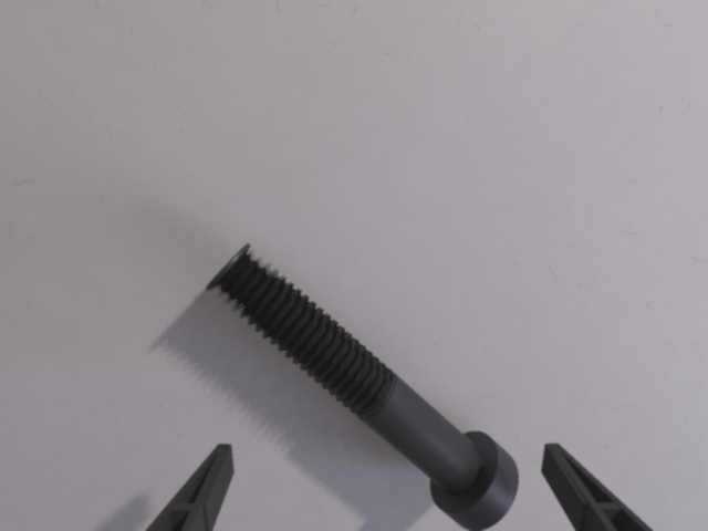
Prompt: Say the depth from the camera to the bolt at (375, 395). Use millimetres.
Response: 130

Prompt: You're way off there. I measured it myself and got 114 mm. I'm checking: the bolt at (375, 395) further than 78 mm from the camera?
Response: yep

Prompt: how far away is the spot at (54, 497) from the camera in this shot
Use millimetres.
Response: 152

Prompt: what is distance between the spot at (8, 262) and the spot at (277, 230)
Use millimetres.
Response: 84

